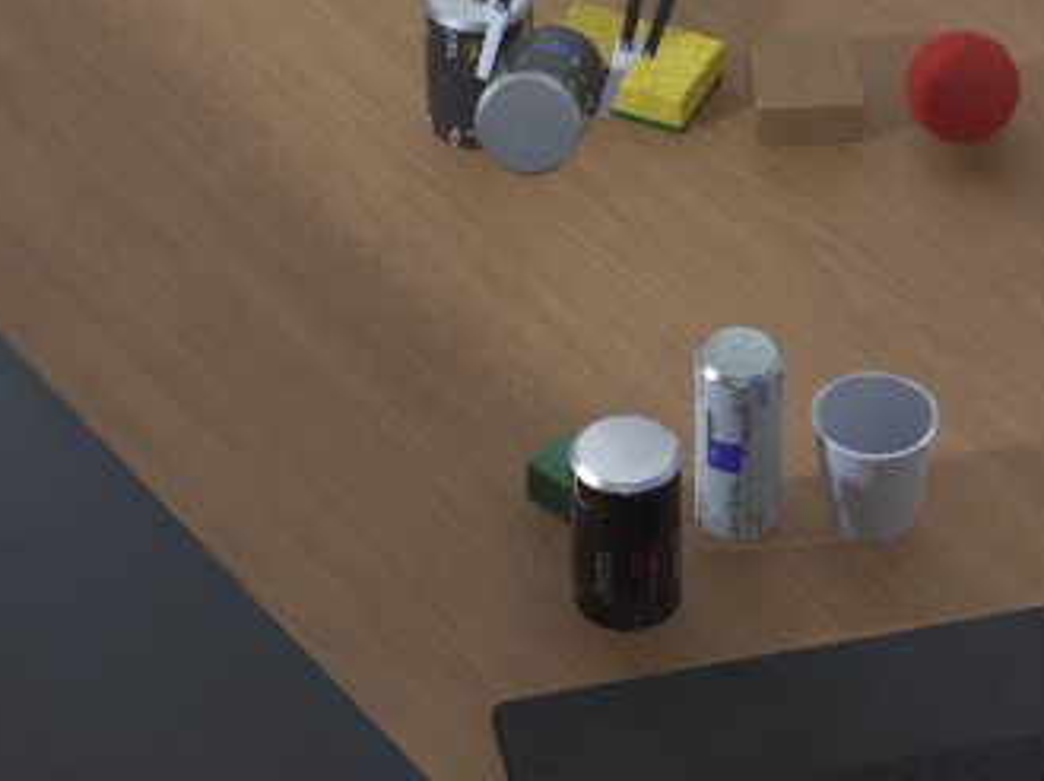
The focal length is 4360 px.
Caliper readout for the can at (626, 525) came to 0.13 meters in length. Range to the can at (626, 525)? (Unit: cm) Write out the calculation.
Actual span = 13.0 cm, as given
Opposite edges: (626, 417), (626, 630)
Apparent span = 630 - 417 = 213 px
Depth = focal length * actual span / apparent span = 4360 * 13.0 / 213 = 266.1 cm
